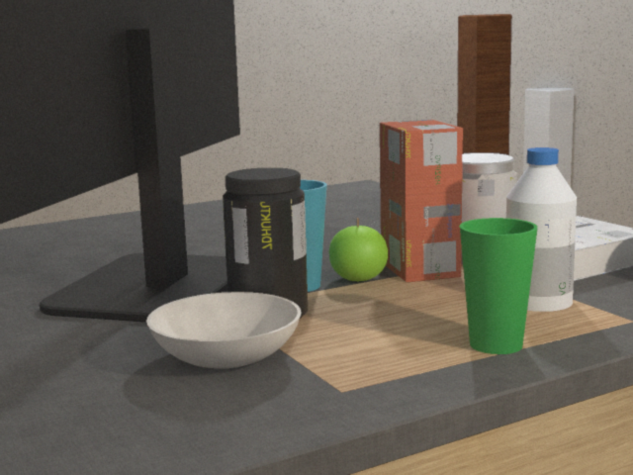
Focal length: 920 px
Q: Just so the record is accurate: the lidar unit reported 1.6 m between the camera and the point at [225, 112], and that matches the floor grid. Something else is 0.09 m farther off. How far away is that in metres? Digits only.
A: 1.69
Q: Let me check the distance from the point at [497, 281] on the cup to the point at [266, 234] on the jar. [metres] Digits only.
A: 0.293
